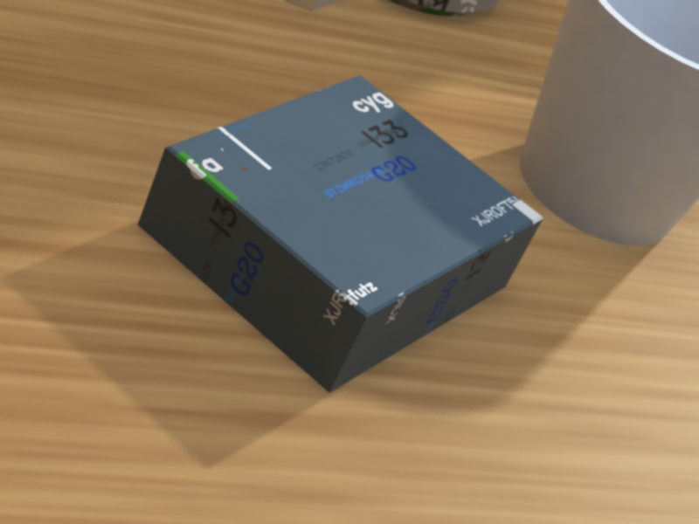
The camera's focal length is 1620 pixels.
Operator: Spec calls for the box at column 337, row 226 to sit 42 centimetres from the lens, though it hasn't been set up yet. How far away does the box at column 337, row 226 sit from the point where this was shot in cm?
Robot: 44.2
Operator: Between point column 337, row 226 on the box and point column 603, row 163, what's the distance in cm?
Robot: 11.9
